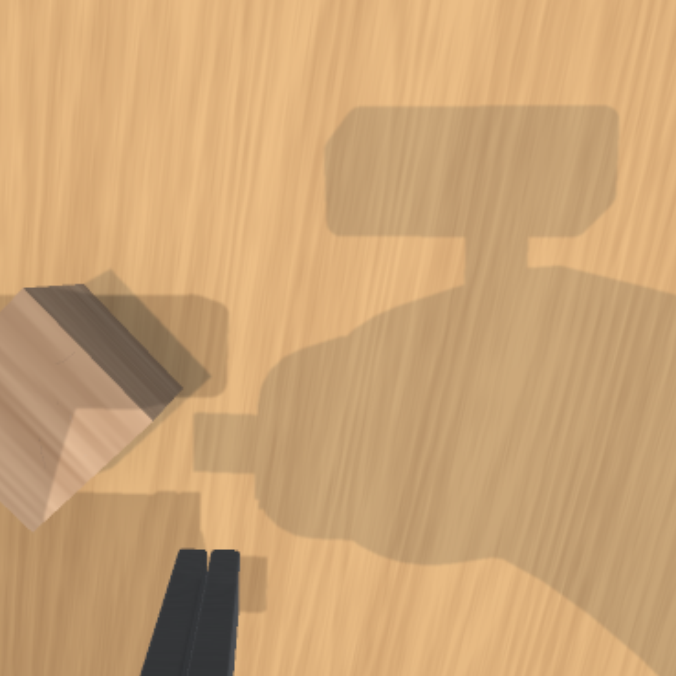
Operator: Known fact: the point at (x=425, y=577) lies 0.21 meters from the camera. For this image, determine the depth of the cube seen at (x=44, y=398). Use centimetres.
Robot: 15
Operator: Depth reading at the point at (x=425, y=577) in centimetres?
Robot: 21
